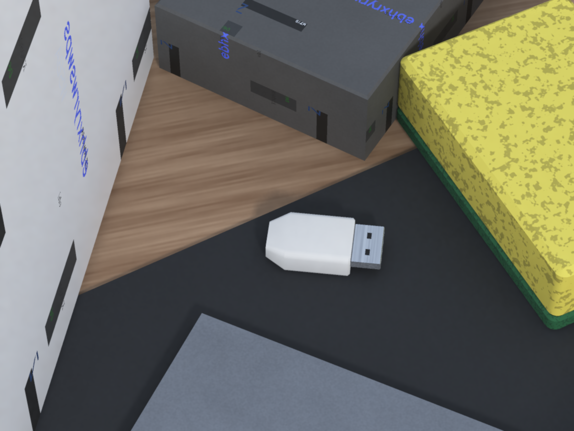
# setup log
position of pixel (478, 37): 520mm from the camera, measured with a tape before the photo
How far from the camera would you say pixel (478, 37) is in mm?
520mm

